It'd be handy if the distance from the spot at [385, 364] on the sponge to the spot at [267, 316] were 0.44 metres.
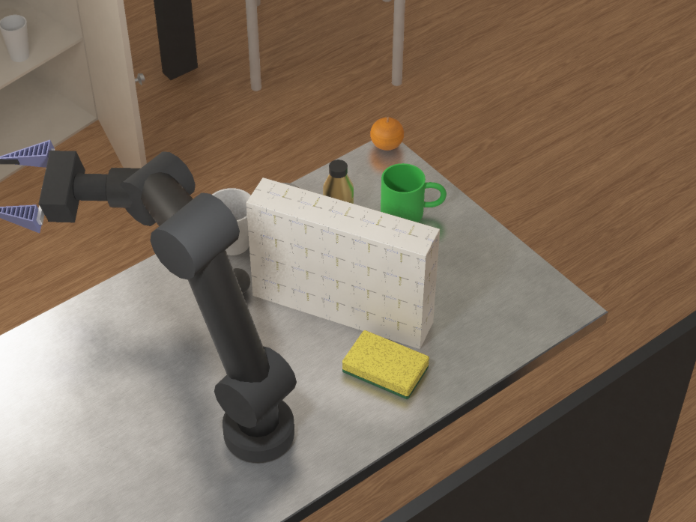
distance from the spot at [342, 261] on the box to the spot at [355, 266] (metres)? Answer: Approximately 0.02 metres.
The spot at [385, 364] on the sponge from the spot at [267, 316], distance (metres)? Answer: Approximately 0.22 metres.
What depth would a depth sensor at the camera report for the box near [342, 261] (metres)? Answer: Approximately 2.04 metres.
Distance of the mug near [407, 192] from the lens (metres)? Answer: Approximately 2.24 metres.
